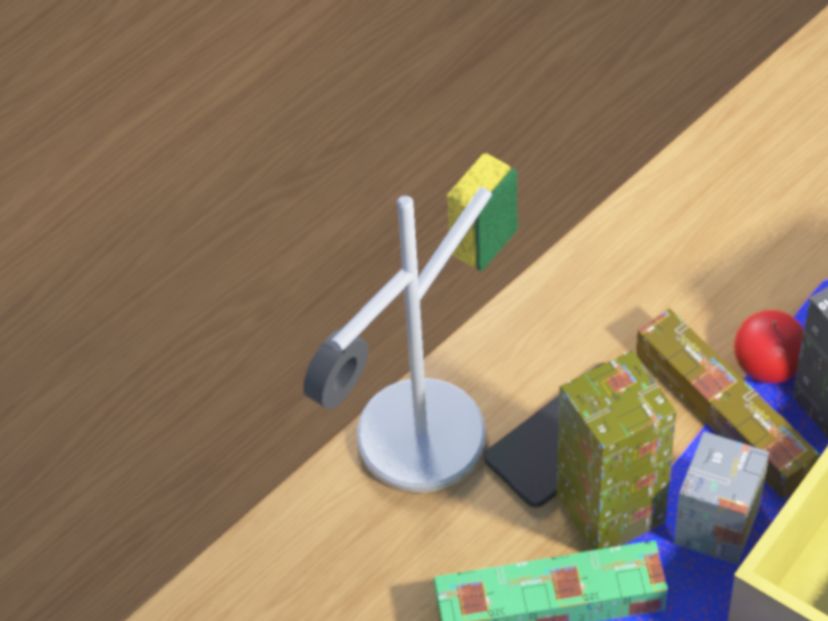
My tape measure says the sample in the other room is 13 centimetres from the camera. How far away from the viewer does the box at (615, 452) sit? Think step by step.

True size ~ 9.7 cm
Edge pixels: (559, 449), (671, 451)
Size in pixels = sqrt((671 - 559)**2 + (451 - 449)**2) = 112 px
Focal length ~ 2500 px
Distance = focal length * true size / size in pixels = 2500 * 9.7 / 112 = 216.5 cm
